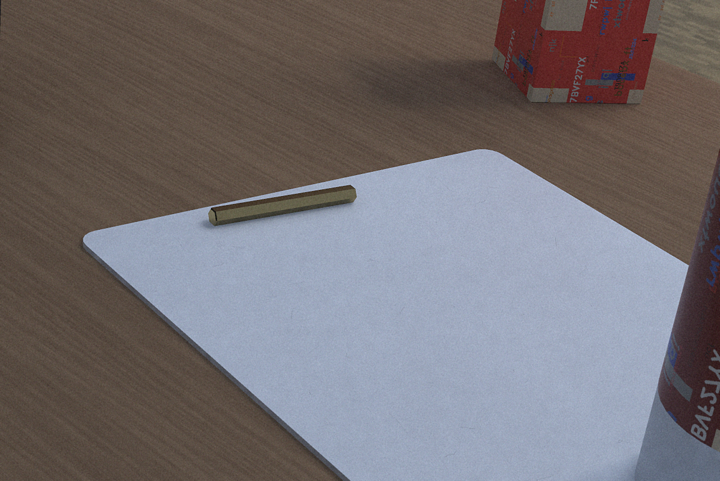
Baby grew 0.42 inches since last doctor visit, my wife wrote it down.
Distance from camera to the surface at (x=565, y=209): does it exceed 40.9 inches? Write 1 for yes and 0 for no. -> 0
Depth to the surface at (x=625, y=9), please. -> Approximately 35.5 inches.
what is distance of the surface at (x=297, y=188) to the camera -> The camera is 30.1 inches from the surface at (x=297, y=188).
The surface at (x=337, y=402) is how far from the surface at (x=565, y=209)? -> Straight line: 9 inches.
